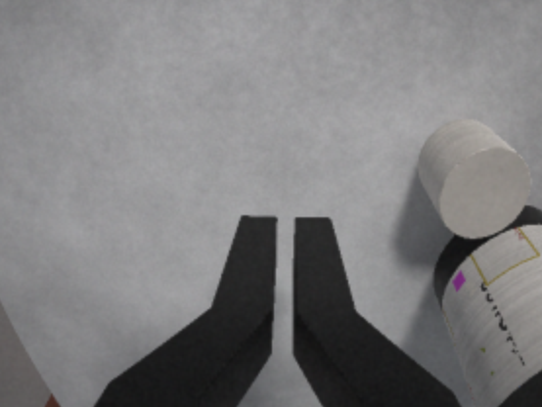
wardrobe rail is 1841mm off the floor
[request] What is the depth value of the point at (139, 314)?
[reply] Close to 182mm.
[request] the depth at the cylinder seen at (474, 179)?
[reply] Roughly 110mm.
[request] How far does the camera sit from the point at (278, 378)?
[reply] Roughly 198mm.
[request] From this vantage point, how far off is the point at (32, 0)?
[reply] Maybe 115mm.
